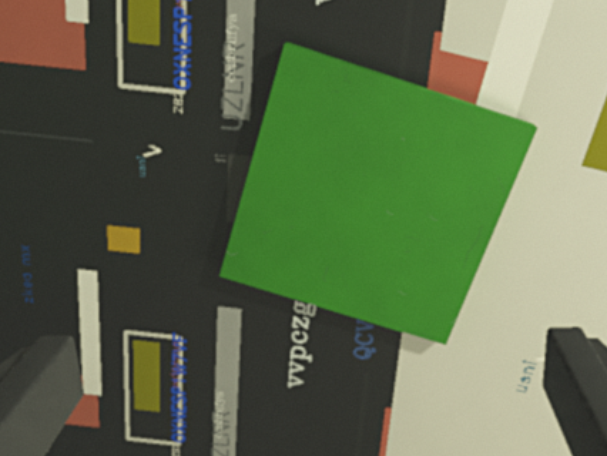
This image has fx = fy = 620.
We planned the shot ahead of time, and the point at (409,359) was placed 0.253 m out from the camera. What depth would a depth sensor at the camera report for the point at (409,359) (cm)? 25.3 centimetres
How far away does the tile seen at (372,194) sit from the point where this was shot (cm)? 22.1 centimetres
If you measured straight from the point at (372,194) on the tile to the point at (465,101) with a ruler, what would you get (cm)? 4.6 centimetres
